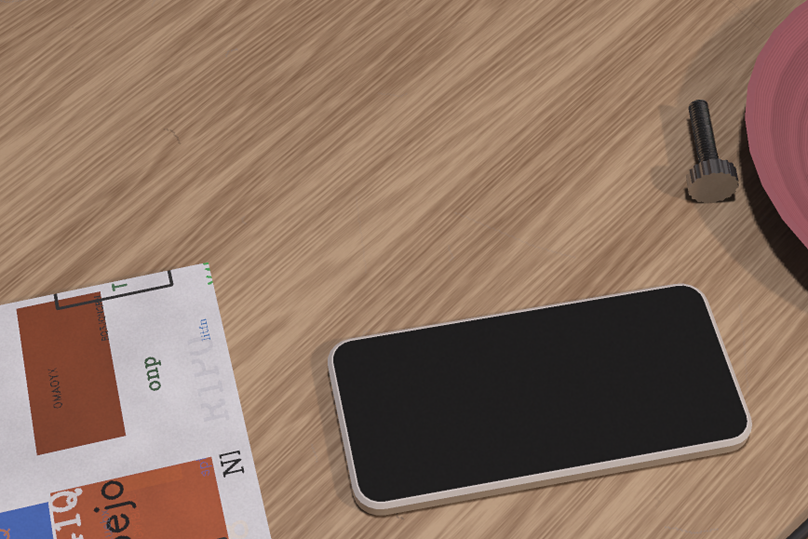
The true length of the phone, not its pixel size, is 14cm.
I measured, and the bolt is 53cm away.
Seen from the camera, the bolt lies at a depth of 53cm.
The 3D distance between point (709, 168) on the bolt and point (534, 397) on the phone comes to 11.7cm.
